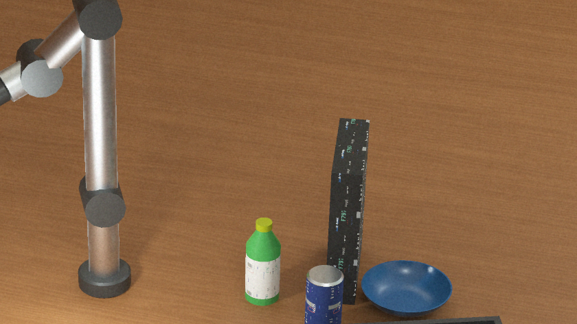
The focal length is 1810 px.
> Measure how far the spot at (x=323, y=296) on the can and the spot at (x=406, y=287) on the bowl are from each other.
Roughly 0.25 m.
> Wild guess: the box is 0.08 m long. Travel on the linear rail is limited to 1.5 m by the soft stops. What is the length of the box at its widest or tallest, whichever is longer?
Roughly 0.29 m.
